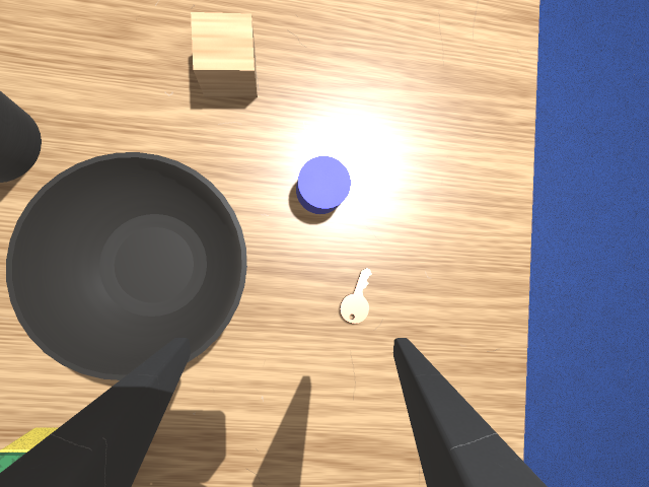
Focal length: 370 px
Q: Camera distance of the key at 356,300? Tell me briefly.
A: The key at 356,300 sits about 10.3 inches away.
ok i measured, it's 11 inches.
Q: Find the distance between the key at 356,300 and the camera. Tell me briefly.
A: It's 11 inches away.
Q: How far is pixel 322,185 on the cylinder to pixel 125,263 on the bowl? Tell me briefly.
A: I get 5.9 inches.
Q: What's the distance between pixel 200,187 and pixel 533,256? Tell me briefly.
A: Straight line: 50.3 inches.
